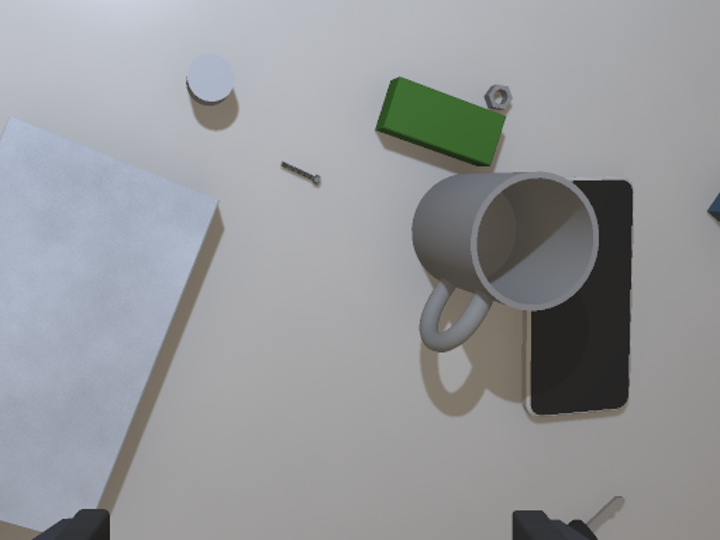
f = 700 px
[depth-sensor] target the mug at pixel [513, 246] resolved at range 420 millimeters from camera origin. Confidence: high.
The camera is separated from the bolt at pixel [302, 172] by 381 millimeters.
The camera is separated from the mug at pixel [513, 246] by 420 millimeters.
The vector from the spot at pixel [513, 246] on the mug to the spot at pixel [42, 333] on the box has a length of 264 millimeters.
